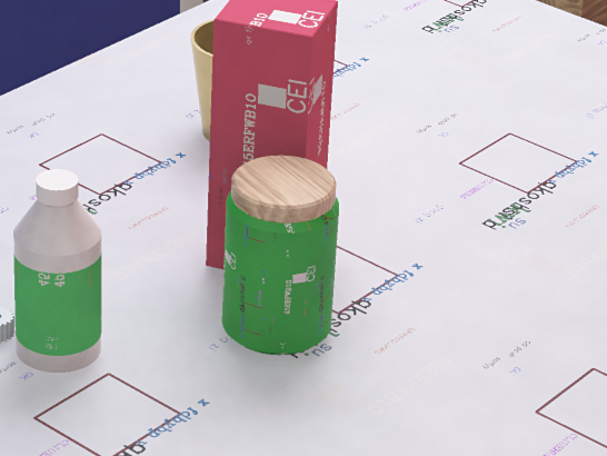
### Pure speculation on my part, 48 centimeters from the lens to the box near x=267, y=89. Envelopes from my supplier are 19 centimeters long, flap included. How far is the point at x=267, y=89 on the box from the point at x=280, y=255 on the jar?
It's about 14 centimeters.

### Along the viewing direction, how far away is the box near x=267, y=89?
Around 163 centimeters.

